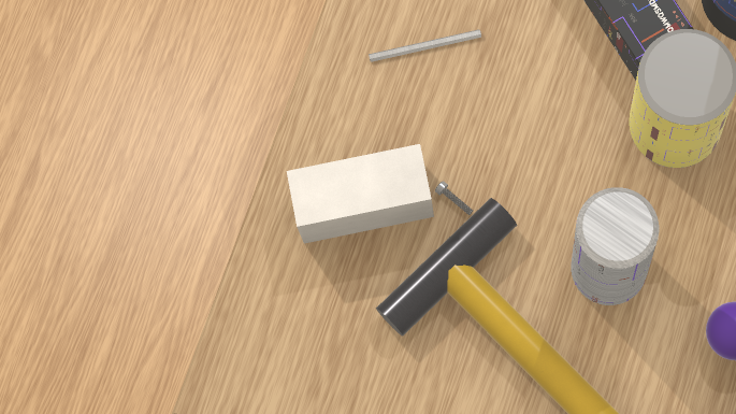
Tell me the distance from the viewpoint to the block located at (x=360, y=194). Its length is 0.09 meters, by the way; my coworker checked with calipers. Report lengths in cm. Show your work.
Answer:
Actual size ≈ 9.0 cm, as given
Edge pixels: (294, 207), (426, 180)
Size in pixels = √((426 − 294)² + (207 − 180)²) = 135 px
Focal length ≈ 2180 px
Depth = focal length × actual size ÷ size in pixels = 2180 × 9.0 ÷ 135 = 145.3 cm
